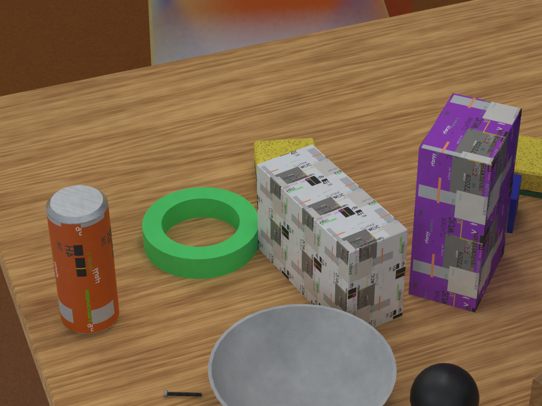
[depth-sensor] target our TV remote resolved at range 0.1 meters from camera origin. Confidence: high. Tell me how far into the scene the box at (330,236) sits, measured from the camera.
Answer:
about 1.161 meters
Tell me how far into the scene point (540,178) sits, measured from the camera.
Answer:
about 1.353 meters
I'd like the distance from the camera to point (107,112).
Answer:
about 1.5 meters
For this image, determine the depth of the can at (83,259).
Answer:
about 1.154 meters
